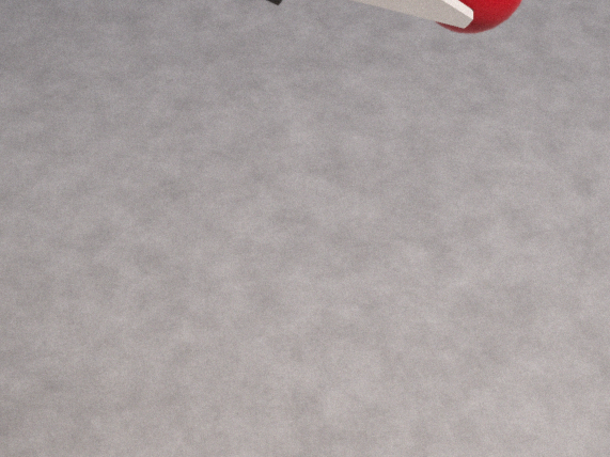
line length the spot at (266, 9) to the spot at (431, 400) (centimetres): 105
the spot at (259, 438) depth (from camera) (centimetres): 140
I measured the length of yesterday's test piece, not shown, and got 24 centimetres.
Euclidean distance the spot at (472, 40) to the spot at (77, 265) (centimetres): 98
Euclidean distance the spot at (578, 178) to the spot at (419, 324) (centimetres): 46
